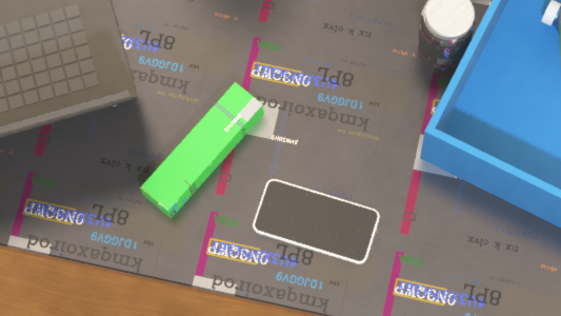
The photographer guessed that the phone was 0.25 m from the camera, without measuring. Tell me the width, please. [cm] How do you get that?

Distance ≈ 193.5 cm
Edges: (308, 247), (324, 194)
Size in pixels = √((324 − 308)² + (247 − 194)²) = 55 px
Focal length ≈ 1610 px
Actual size = distance × size in pixels ÷ focal length = 193.5 × 55 ÷ 1610 = 6.6 cm
